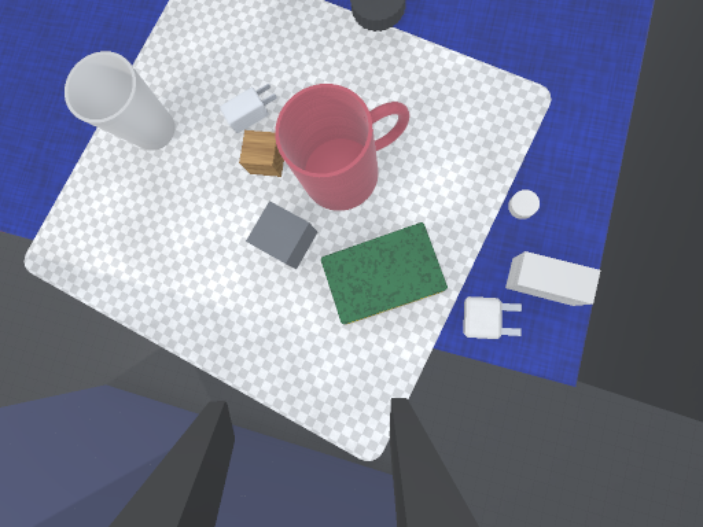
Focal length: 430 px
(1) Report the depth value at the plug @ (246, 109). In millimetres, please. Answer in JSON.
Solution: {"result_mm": 426}
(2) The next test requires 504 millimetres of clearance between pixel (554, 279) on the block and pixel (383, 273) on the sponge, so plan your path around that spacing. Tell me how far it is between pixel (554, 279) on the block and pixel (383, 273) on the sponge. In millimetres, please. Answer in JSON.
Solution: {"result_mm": 142}
